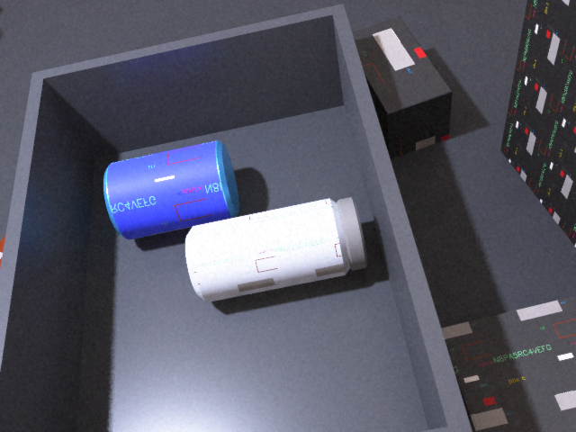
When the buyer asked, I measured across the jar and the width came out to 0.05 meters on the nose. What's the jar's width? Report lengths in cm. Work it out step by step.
Physical size = 5.0 cm (from the question)
There's nothing to calculate: the width is 5.0 cm.
